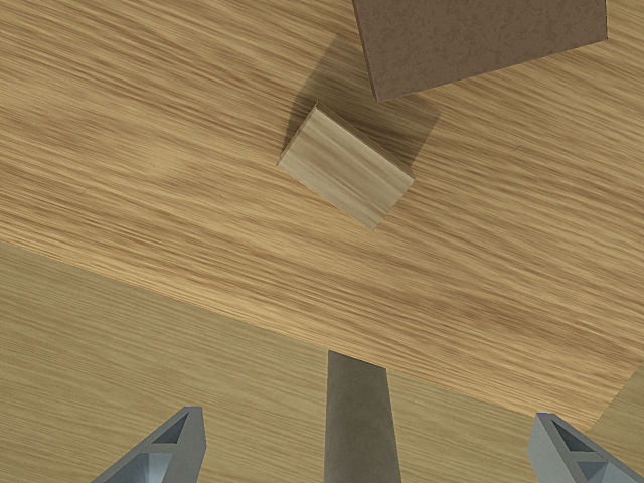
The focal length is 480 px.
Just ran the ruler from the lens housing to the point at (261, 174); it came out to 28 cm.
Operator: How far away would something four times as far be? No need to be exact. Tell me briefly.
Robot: It works out to 112 cm.
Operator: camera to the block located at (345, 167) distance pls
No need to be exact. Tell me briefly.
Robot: The depth is 25 cm.
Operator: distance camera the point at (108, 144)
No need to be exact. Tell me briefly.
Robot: That's 28 cm.
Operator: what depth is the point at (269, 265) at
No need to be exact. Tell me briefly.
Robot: The camera is 30 cm from the point at (269, 265).
